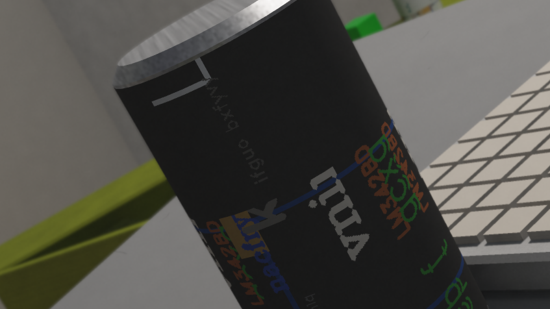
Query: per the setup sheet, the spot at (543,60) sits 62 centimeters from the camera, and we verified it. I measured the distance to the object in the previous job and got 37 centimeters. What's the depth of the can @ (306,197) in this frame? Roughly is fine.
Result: ~34 centimeters
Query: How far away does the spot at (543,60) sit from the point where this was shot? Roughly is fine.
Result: 62 centimeters
